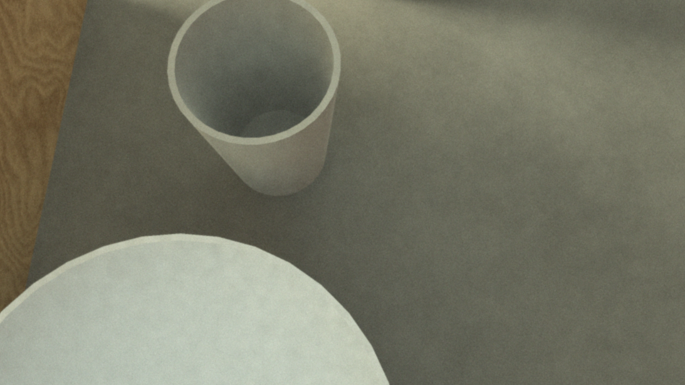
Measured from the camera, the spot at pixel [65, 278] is 13.4 inches away.
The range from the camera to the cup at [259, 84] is 16 inches.
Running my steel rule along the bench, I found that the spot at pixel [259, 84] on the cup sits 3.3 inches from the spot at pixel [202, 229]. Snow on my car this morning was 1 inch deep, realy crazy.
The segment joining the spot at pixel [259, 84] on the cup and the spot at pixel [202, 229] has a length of 3.3 inches.
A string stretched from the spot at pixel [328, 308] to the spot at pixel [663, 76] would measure 9.6 inches.
